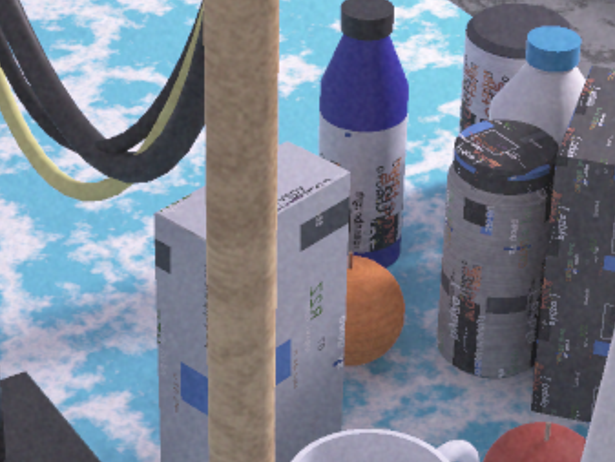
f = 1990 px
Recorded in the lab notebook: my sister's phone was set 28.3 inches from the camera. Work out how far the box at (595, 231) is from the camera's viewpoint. The camera sees the box at (595, 231) at a depth of 39.3 inches.
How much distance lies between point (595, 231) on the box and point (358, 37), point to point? Taking depth into account, point (595, 231) on the box and point (358, 37) are 7.5 inches apart.
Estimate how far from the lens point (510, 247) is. The z-distance from the camera to point (510, 247) is 40.9 inches.
